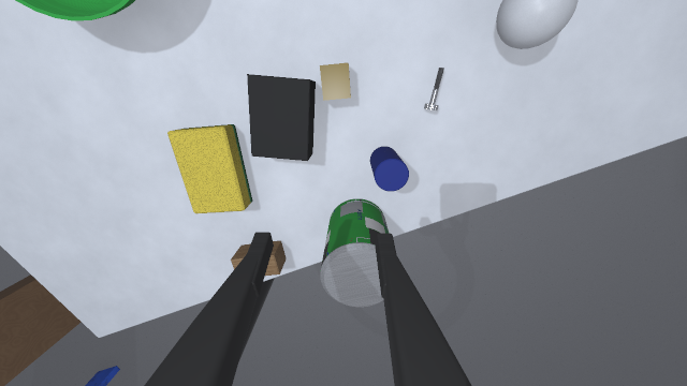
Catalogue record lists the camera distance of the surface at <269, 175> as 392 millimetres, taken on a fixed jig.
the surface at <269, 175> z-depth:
392 millimetres
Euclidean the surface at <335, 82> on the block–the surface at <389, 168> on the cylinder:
130 millimetres
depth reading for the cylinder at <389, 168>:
298 millimetres
